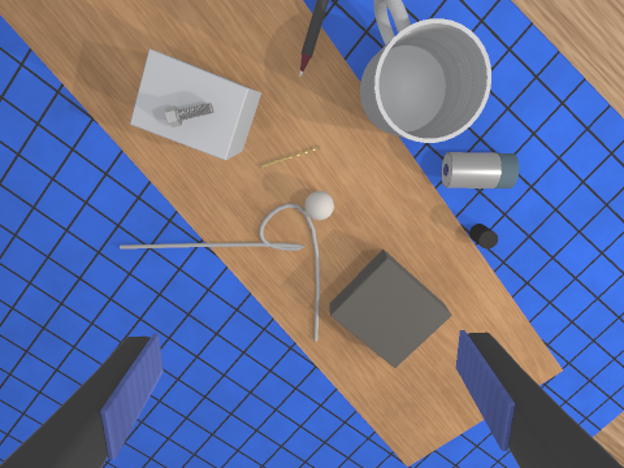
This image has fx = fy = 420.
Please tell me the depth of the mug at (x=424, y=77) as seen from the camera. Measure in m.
0.381 meters
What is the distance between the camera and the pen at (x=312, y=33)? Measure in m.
0.367 meters
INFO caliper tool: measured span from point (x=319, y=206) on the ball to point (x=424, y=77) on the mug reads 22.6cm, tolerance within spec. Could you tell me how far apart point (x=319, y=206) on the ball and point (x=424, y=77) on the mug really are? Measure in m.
0.226 meters
